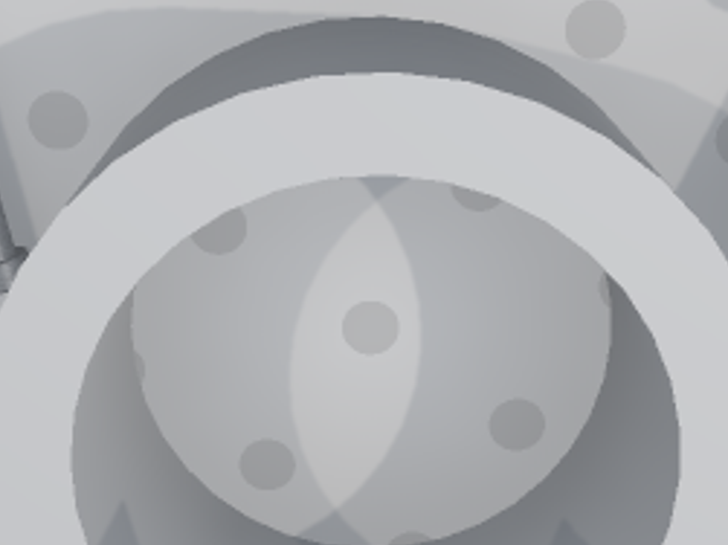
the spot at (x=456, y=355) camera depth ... 220mm
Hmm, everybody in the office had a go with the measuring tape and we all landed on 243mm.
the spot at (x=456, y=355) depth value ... 243mm
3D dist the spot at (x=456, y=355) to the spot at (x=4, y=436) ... 85mm
